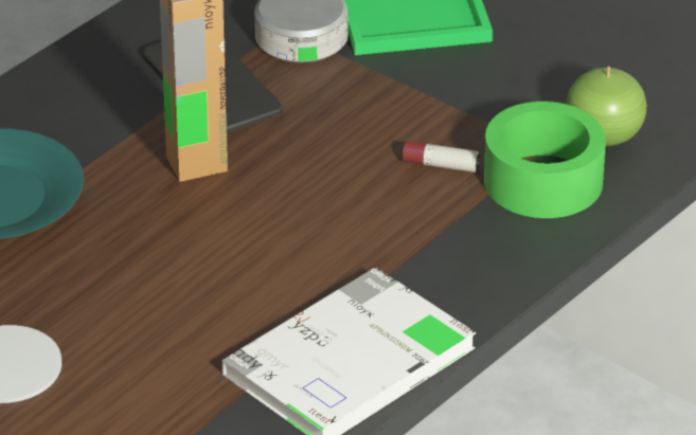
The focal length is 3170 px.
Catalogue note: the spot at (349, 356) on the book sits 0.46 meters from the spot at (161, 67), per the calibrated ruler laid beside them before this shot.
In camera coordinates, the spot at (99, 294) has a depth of 2.73 meters.
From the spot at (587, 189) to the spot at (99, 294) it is 0.44 meters.
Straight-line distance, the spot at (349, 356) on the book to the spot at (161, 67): 0.46 meters.
